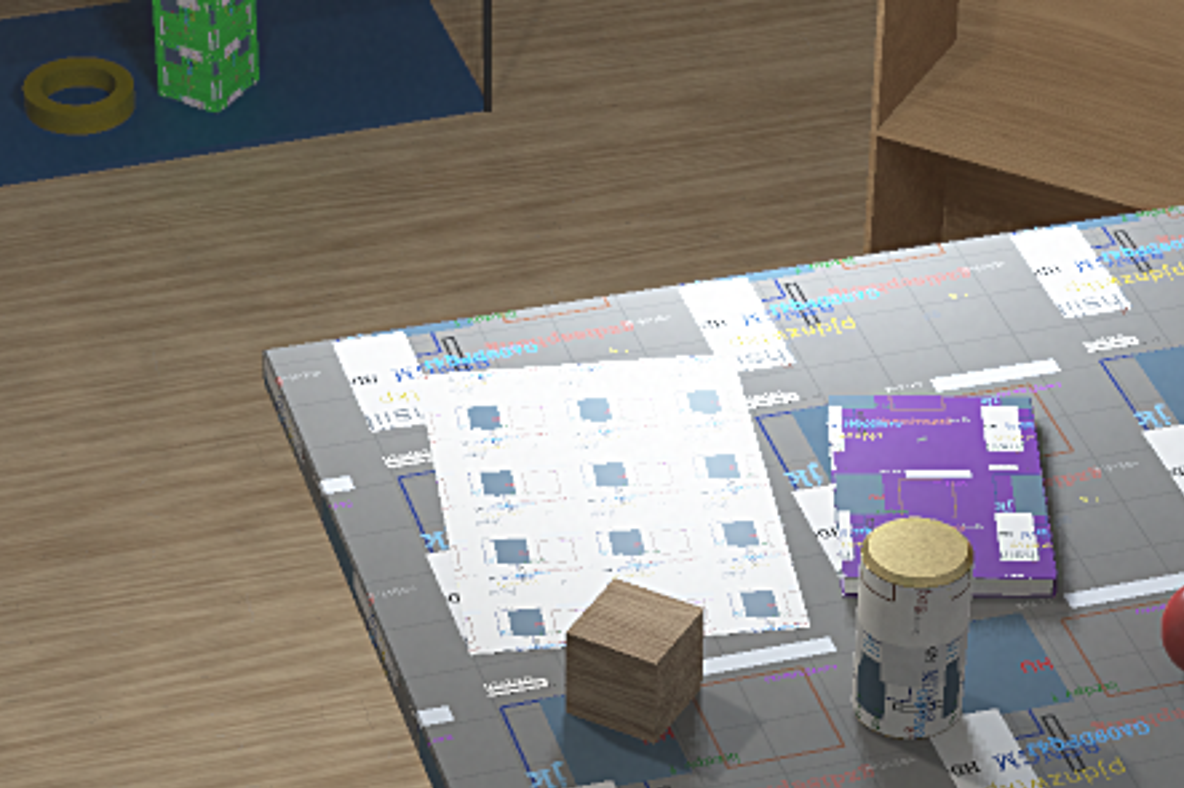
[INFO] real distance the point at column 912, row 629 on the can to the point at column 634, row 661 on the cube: 0.16 meters
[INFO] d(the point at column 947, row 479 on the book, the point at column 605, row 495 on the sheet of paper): 0.22 meters
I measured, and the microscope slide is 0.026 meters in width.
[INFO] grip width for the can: 0.06 meters
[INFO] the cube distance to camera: 2.48 meters
